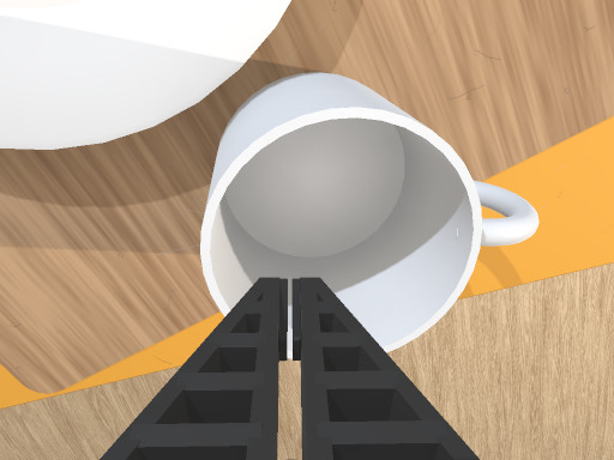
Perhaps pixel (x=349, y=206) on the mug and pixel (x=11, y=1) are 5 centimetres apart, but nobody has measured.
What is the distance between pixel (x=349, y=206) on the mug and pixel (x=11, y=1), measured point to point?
Approximately 15.9 centimetres
